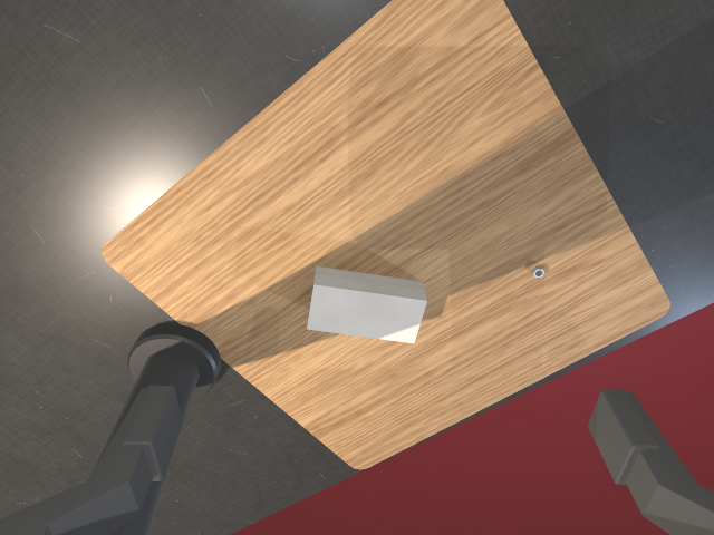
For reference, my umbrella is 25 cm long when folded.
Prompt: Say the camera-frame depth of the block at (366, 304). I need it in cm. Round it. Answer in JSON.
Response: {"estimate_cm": 46}

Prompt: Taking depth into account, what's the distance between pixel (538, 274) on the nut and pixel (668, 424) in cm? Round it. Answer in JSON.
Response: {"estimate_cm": 172}

